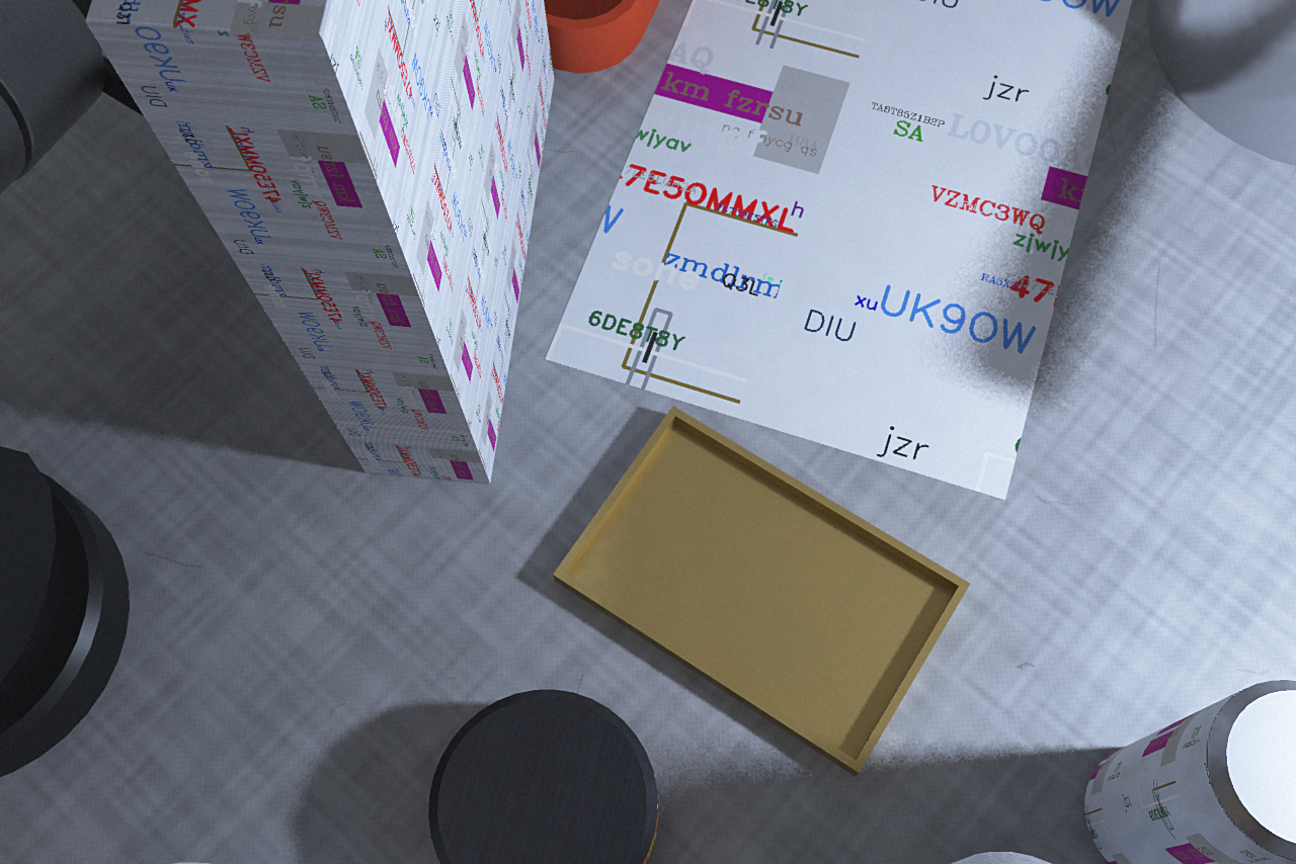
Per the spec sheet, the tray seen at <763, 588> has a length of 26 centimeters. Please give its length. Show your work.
True span = 26.0 cm (your figure)
Answer: 26.0 cm
